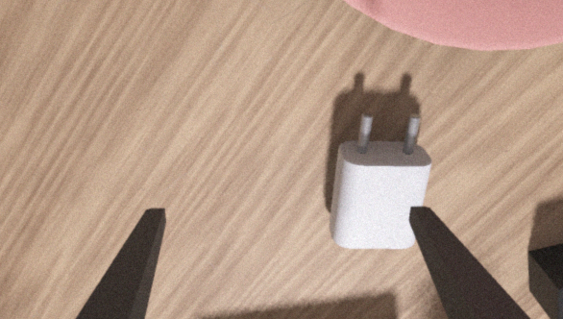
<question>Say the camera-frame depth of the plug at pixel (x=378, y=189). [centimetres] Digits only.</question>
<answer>20.1</answer>
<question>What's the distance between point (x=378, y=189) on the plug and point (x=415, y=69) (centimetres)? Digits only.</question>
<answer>5</answer>
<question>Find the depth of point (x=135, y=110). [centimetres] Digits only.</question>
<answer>19.8</answer>
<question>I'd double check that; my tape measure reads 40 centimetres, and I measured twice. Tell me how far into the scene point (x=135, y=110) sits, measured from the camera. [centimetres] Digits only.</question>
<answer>40</answer>
